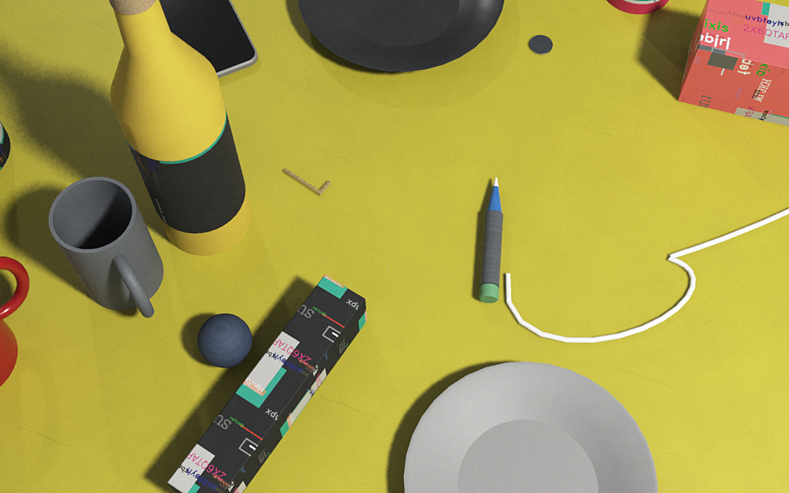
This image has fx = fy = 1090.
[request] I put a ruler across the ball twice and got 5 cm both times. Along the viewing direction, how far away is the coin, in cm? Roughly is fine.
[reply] ~122 cm
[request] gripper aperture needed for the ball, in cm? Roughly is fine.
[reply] 5 cm
